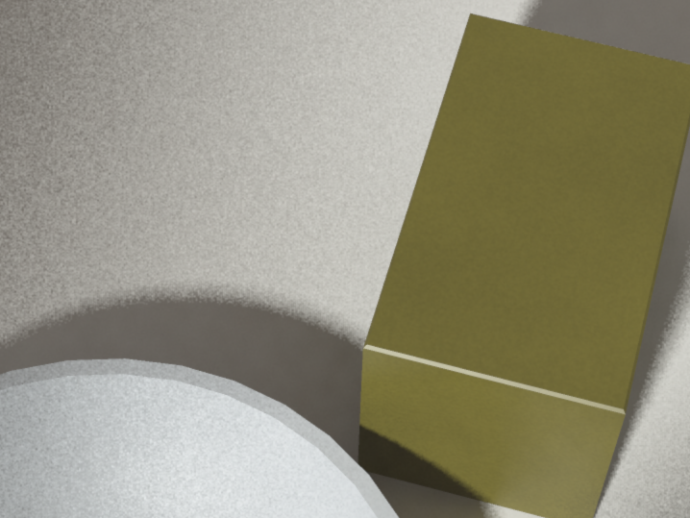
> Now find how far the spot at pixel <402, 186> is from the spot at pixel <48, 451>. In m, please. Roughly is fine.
Estimated: 0.09 m.
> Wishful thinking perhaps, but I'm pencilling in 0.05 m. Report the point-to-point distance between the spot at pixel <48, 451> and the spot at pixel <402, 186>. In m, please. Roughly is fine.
approx 0.09 m
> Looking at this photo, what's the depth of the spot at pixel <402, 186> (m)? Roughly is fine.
That's 0.36 m.
